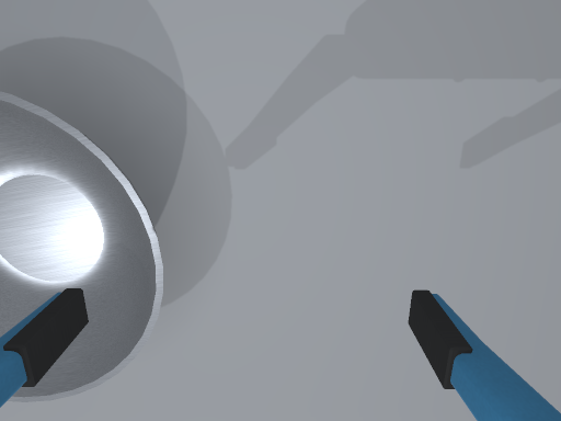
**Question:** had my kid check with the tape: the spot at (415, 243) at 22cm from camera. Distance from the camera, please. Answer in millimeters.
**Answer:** 220 millimeters

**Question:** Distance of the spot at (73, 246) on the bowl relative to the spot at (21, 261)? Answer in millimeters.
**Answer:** about 34 millimeters

